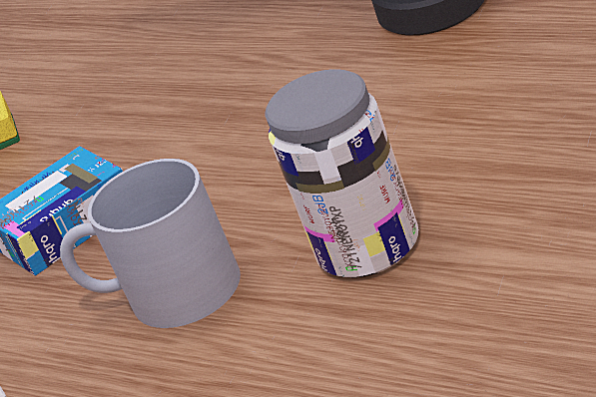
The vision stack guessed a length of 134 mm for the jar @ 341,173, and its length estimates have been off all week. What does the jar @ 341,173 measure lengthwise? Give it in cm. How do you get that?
Distance from the camera ≈ 118.4 cm
Edges: (307, 75), (375, 273)
Size in pixels = √((375 − 307)² + (273 − 75)²) = 209 px
Focal length ≈ 1590 px
Physical size = distance from the camera × size in pixels ÷ focal length = 118.4 × 209 ÷ 1590 = 15.6 cm
